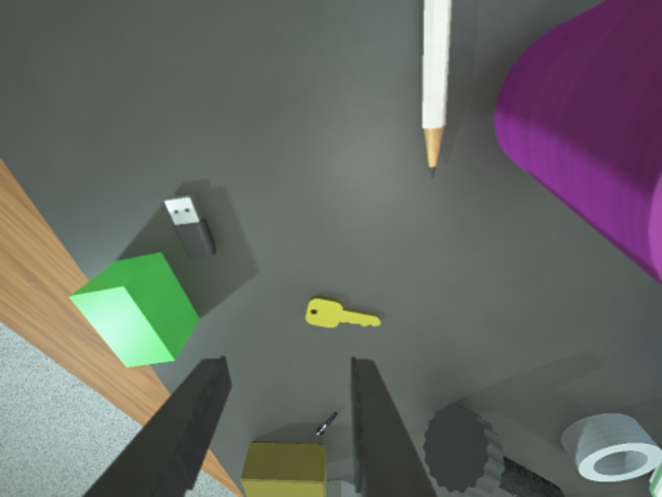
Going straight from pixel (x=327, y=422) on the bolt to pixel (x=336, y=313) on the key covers 10.2cm.
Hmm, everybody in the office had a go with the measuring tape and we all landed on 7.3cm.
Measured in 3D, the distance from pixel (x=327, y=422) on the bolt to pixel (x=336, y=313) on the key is 7.3cm.
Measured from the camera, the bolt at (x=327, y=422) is 15cm away.
